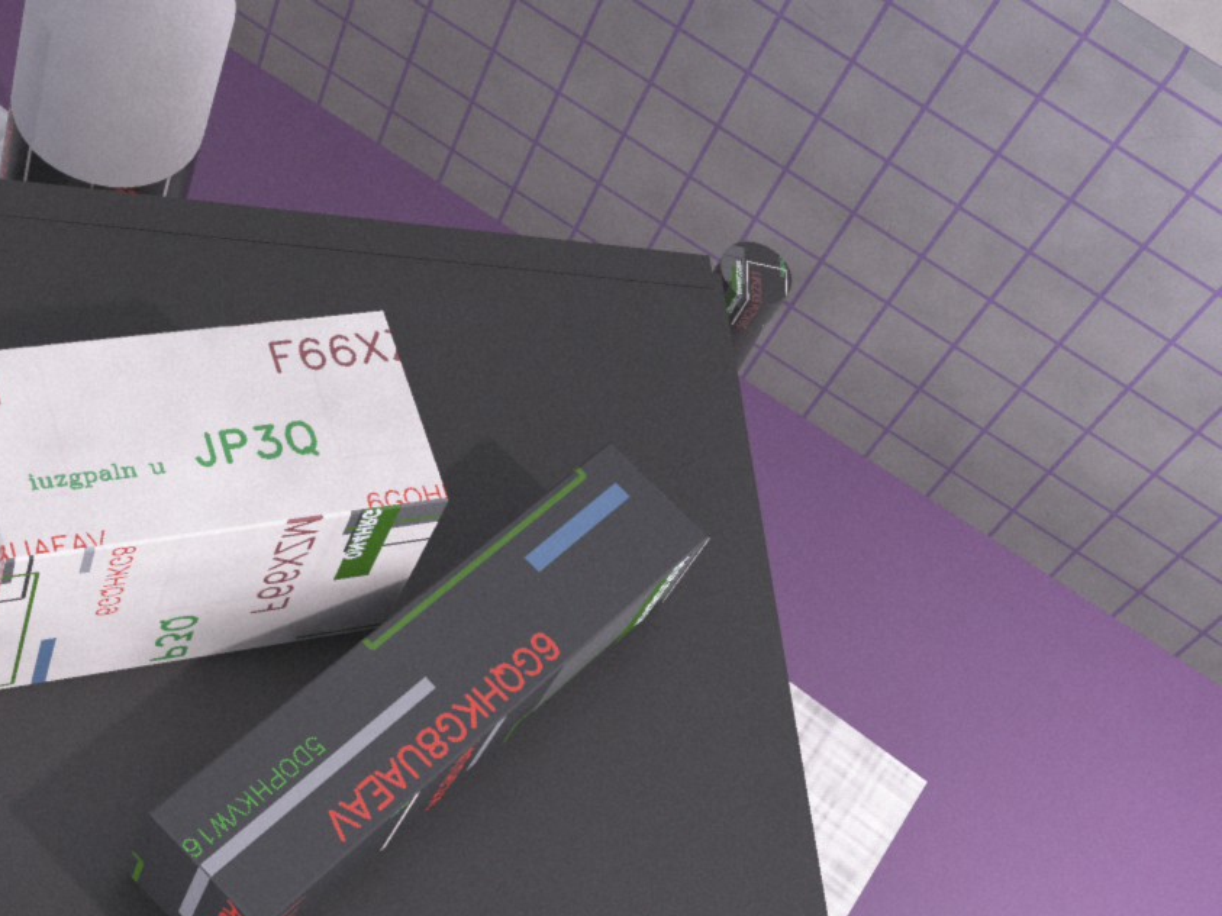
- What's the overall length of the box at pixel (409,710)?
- ~193 millimeters
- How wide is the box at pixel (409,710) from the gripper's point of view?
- ~48 millimeters
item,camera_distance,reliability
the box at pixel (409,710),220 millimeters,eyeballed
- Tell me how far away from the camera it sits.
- ~608 millimeters
